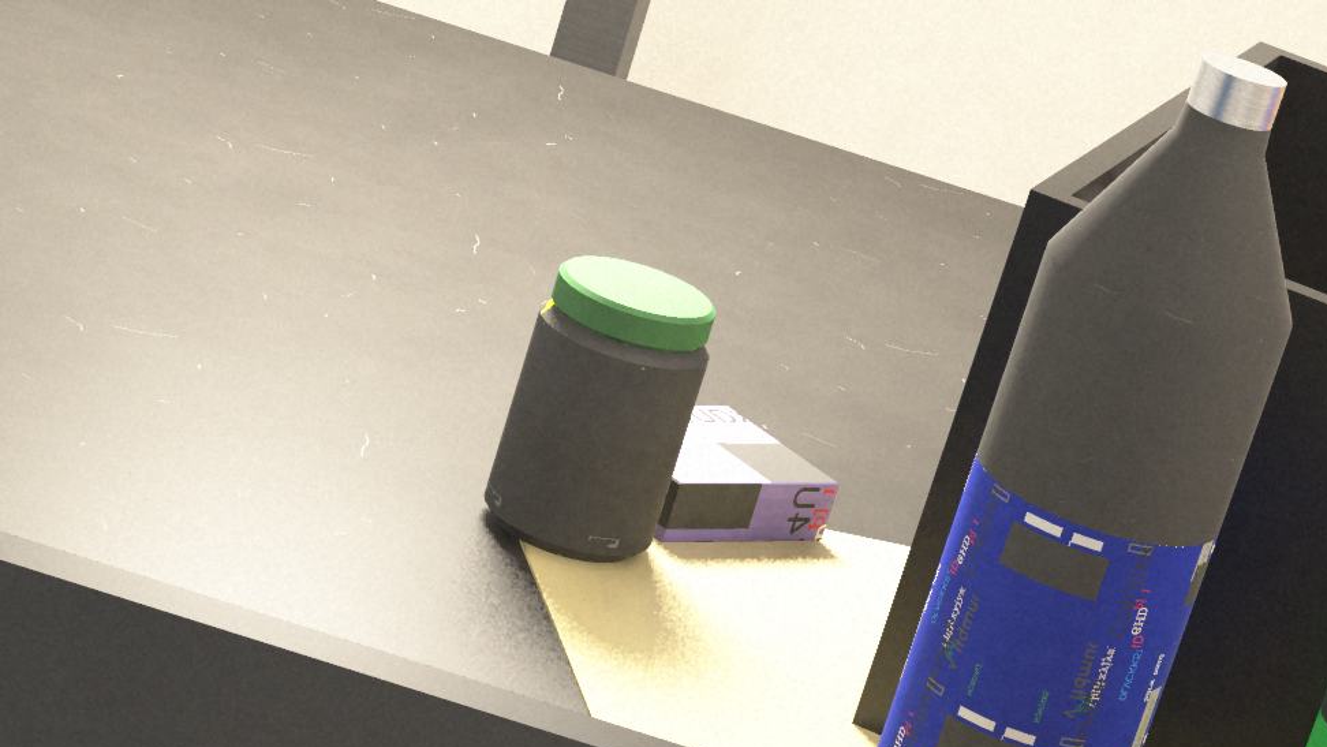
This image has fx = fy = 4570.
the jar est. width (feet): 0.2
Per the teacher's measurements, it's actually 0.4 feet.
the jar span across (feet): 0.4
